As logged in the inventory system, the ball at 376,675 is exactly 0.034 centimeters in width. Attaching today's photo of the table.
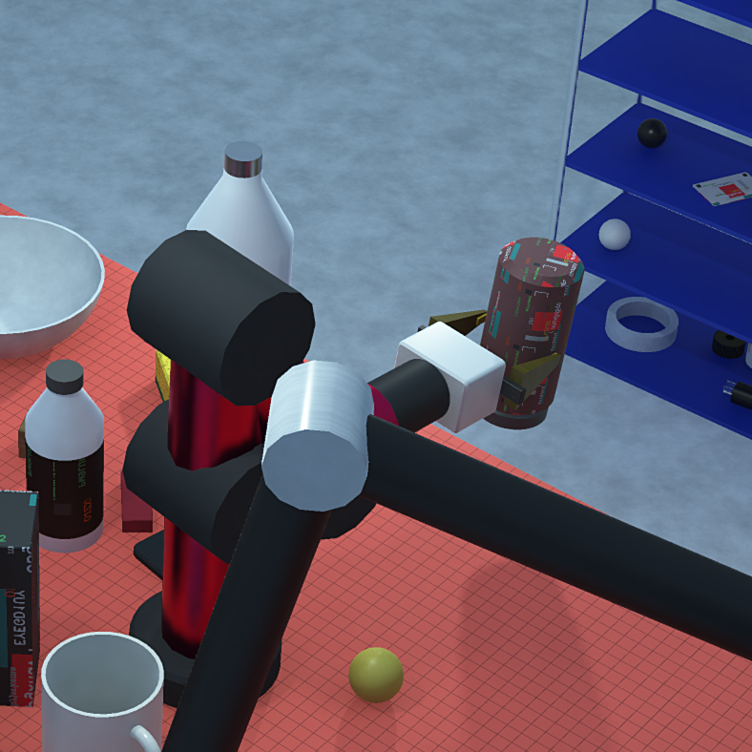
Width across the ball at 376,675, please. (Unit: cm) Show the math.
0.034 centimeters can't be right, so I'll go by the picture.
Depth: about 197.9 cm
Edge pixels: (356, 655), (395, 694)
Size in the image = sqrt((395 - 356)^2 + (694 - 655)^2) = 55 px
Focal length: about 2580 px
Actual size = depth * size in the image / focal length = 197.9 * 55 / 2580 = 4.2 cm
